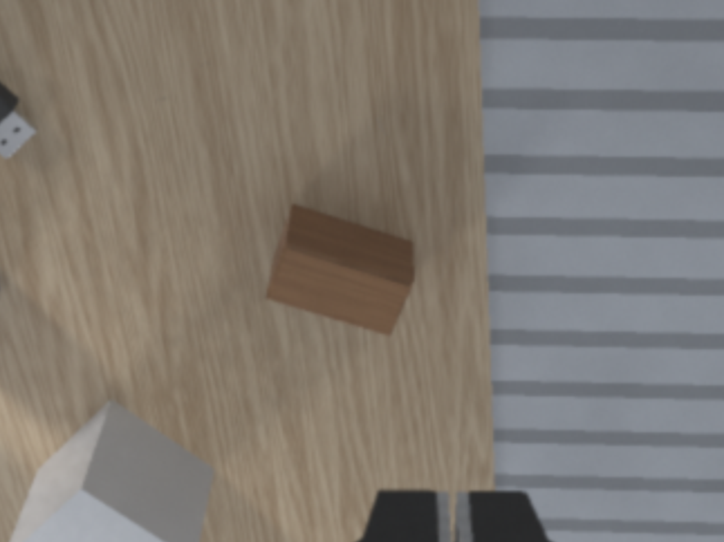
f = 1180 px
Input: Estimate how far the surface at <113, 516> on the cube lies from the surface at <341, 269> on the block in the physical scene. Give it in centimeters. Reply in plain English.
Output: A string stretched from the surface at <341, 269> on the block to the surface at <113, 516> on the cube would measure 11.3 centimeters.
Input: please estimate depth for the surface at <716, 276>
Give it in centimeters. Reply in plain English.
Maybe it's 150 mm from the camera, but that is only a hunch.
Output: The camera depth at the surface at <716, 276> is 37.8 centimeters.
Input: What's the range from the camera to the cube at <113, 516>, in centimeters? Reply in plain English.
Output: The camera is separated from the cube at <113, 516> by 37.8 centimeters.
